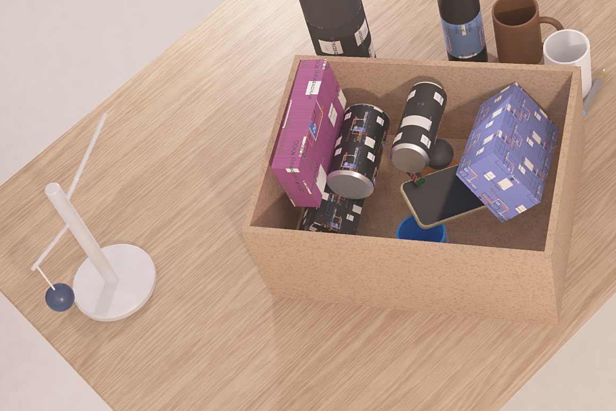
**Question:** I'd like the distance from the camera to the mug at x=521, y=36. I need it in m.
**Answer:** 1.83 m.

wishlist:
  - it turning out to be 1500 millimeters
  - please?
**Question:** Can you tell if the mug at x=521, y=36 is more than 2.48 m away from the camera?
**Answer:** No.

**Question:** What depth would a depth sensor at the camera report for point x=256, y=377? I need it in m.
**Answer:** 1.7 m.

